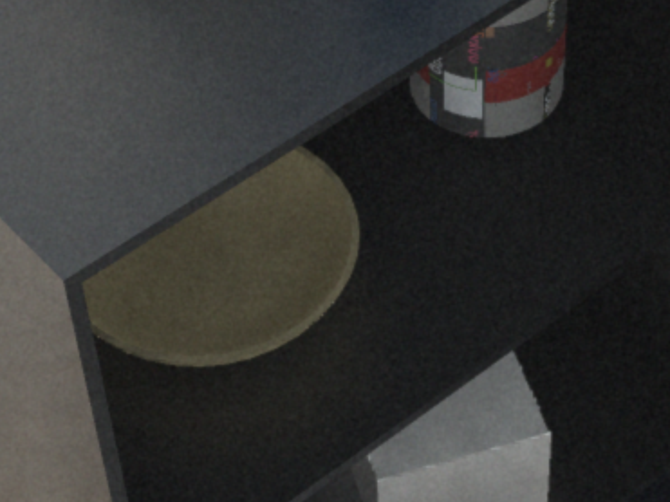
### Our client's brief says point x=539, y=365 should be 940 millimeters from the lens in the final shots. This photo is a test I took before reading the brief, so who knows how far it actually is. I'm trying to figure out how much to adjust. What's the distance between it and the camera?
Relative to the camera, point x=539, y=365 sits at a depth of 1094 millimeters.

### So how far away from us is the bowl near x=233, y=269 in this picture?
The z-distance from the camera to the bowl near x=233, y=269 is 893 millimeters.

